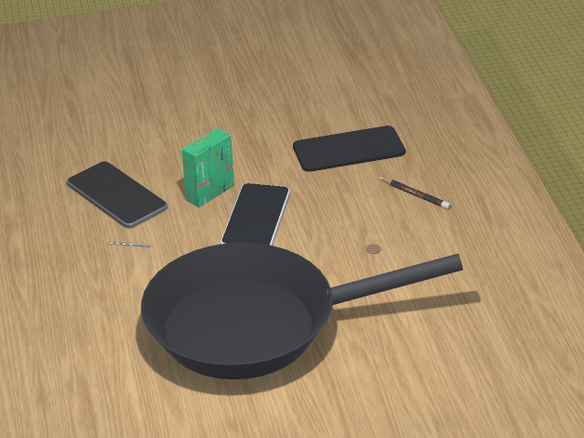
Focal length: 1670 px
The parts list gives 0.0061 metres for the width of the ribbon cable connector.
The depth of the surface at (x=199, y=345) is 2.1 metres.
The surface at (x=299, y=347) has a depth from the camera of 2 metres.
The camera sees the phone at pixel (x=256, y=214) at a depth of 2.3 metres.
